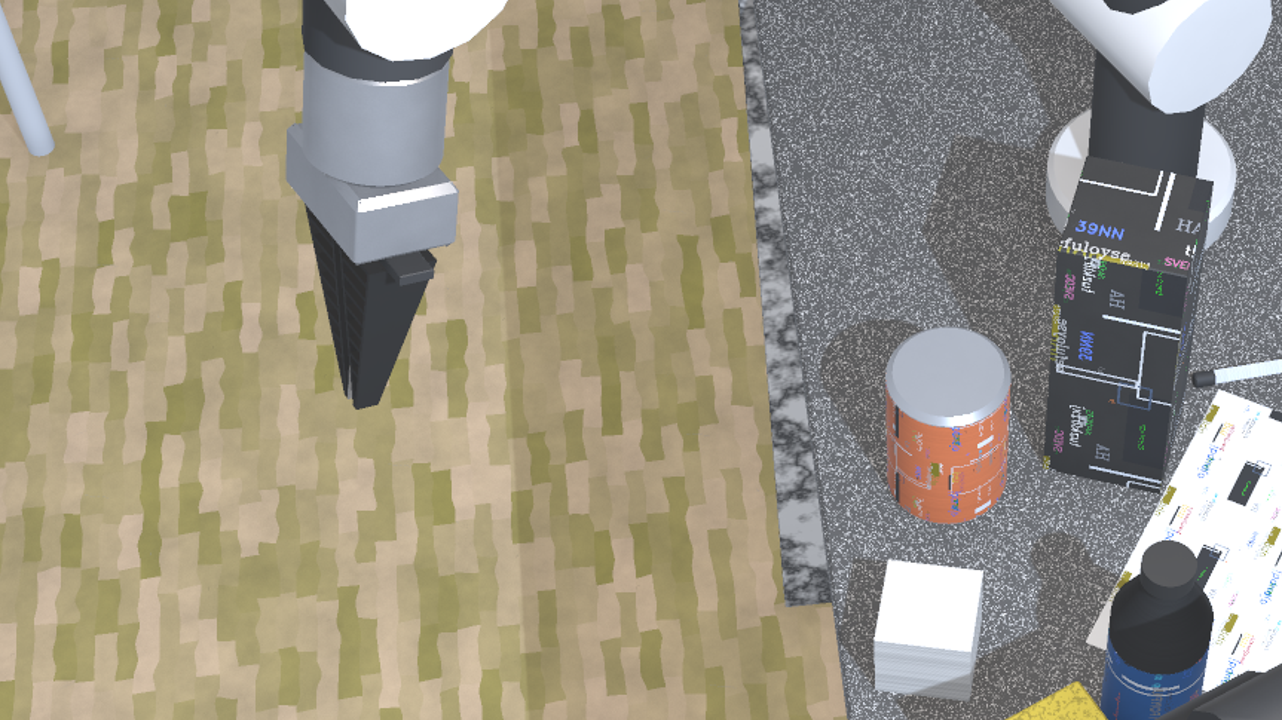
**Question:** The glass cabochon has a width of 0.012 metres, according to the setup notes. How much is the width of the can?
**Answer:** 0.07 metres.

